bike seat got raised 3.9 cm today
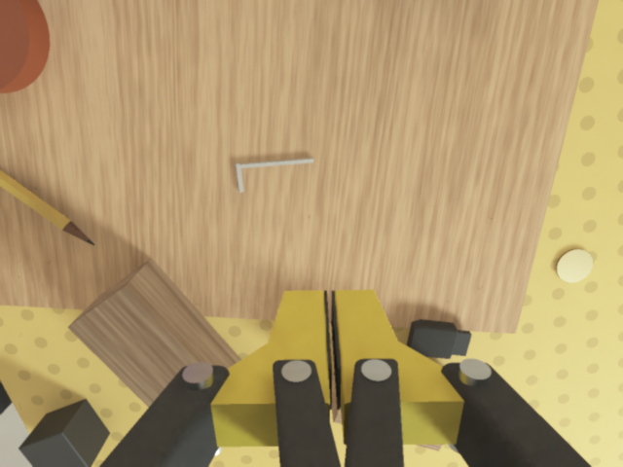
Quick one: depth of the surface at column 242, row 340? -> It's 30.3 cm away.
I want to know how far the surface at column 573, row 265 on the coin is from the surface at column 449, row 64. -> I'd say 15.6 cm.
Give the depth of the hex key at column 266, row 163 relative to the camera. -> That's 26 cm.
